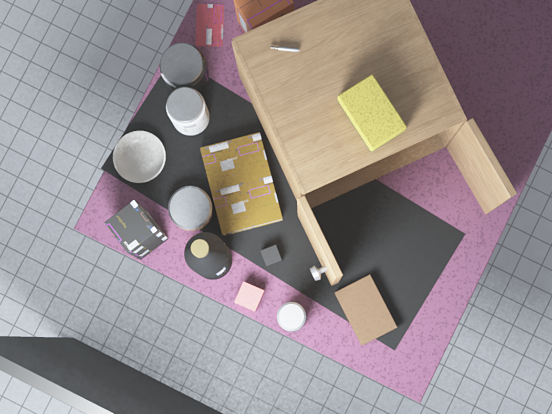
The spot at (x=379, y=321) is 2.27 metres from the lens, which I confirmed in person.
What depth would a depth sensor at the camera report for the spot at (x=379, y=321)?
2.27 metres
